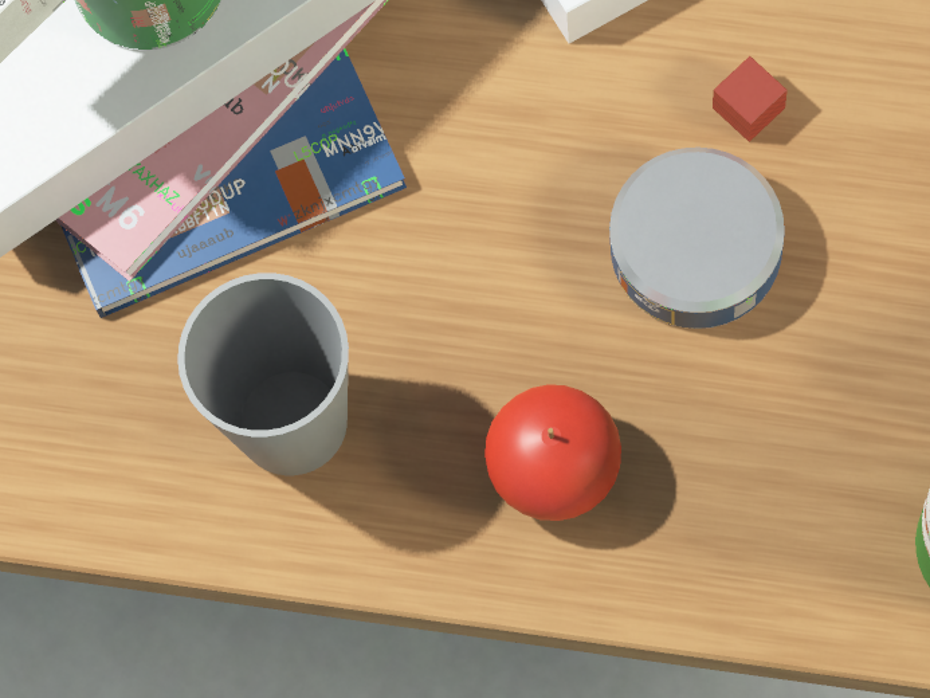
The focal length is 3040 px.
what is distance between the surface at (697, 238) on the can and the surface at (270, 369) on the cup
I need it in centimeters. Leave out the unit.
22
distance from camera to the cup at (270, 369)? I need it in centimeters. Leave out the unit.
148
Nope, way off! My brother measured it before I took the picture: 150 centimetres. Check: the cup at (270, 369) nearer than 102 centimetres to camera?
Nope.
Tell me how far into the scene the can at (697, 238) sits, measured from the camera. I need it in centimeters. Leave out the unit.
149
